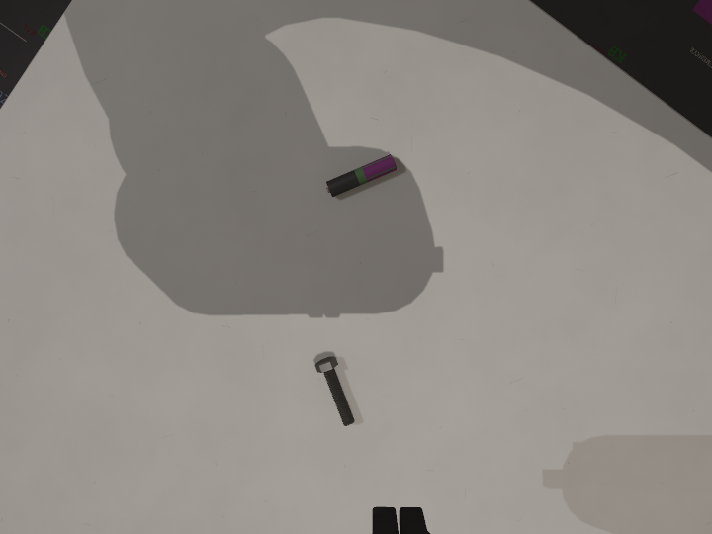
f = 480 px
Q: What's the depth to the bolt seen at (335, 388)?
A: Approximately 303 mm
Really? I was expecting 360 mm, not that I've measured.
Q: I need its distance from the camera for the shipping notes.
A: Approximately 303 mm
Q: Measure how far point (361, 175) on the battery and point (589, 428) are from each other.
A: Approximately 223 mm
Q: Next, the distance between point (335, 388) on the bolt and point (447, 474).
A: Approximately 96 mm
